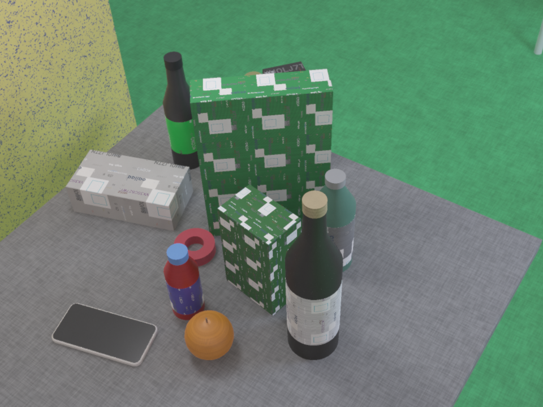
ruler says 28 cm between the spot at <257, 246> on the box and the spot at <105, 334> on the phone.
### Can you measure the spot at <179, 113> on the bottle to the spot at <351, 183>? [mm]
330 millimetres

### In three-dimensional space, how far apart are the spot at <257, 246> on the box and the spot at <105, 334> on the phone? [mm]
280 millimetres

